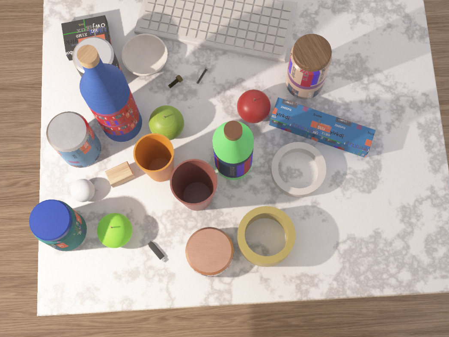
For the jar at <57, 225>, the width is 8cm.
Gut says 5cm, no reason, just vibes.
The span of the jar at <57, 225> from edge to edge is 8cm.
